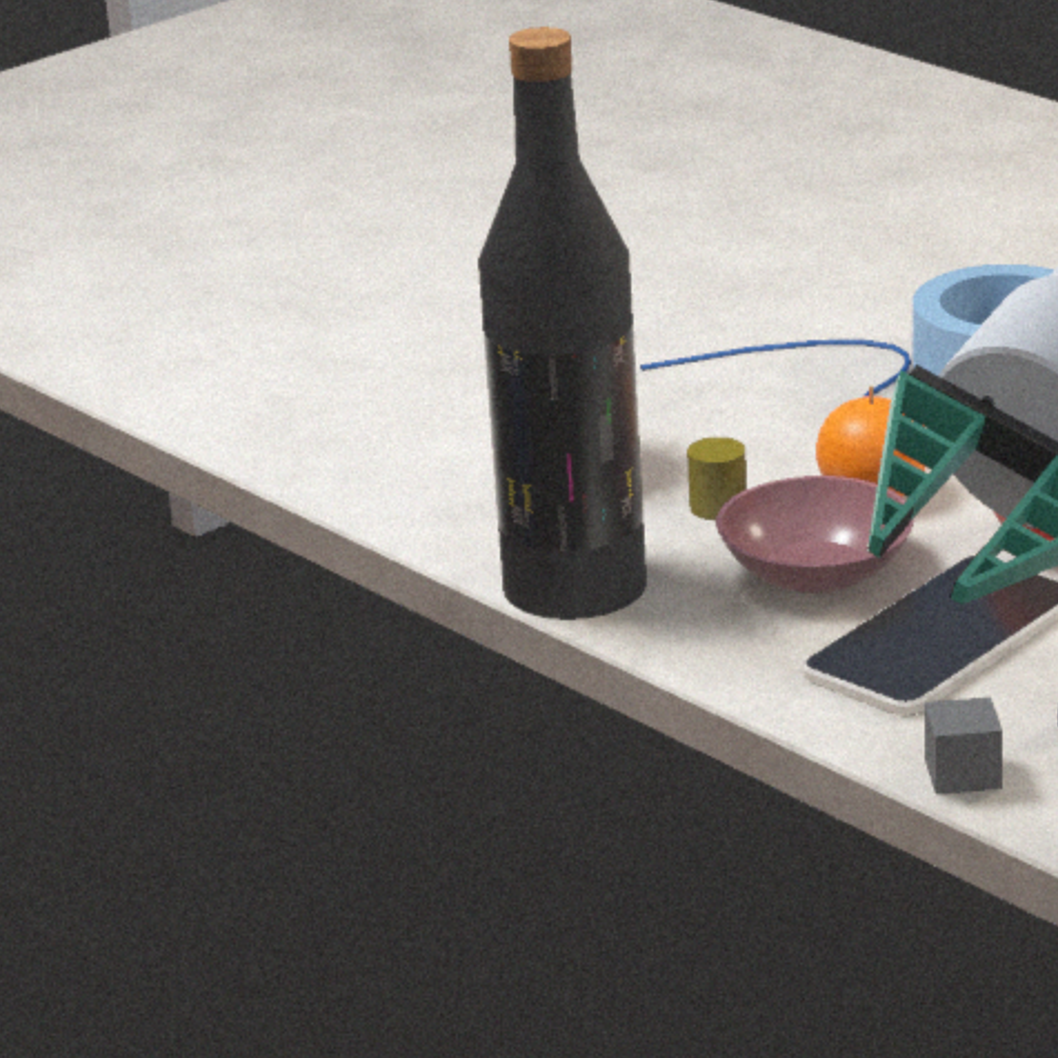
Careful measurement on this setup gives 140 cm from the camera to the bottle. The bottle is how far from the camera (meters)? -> 1.4
